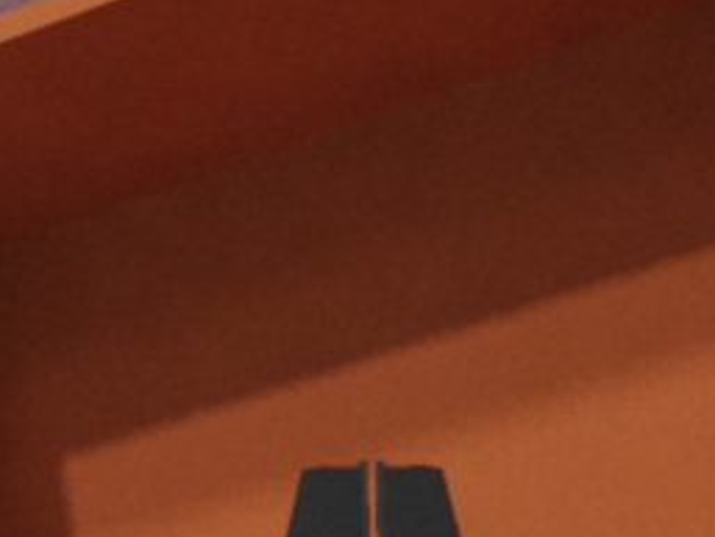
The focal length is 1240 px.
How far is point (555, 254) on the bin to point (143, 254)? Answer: The distance is about 0.105 m.
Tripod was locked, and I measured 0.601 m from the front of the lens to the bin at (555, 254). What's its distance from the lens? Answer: Based on your figure, 0.601 m.
